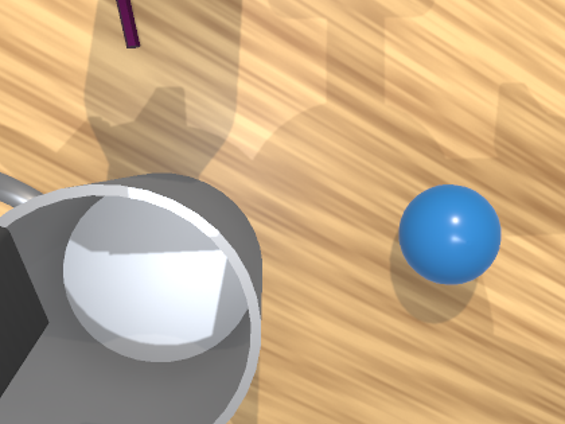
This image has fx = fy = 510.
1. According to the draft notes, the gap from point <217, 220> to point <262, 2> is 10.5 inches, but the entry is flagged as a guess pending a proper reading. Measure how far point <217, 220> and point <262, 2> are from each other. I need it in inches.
~4.3 inches
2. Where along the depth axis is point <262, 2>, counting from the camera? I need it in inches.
~8.6 inches
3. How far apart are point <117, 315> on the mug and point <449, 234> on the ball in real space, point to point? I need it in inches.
~5.7 inches
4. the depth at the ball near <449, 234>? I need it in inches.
~7.5 inches
